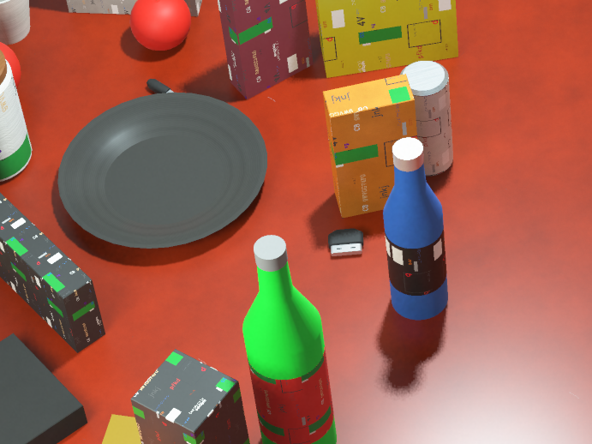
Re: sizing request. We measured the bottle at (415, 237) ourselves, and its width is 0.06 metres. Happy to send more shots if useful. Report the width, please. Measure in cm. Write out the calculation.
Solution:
Actual size ≈ 6.0 cm (from the question)
Answer: 6.0 cm
